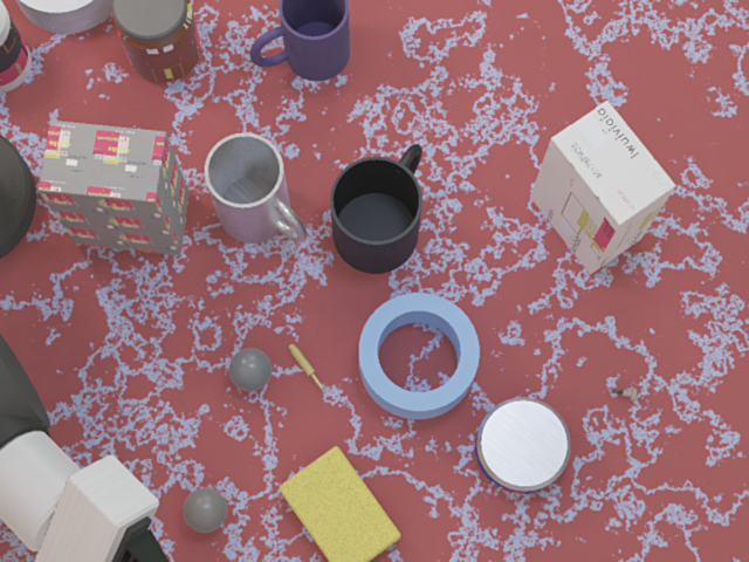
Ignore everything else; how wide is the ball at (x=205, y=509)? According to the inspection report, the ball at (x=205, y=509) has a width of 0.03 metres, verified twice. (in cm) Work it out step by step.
Physical size ≈ 3.0 cm (from the question)
No estimate is needed, so the answer is 3.0 cm.
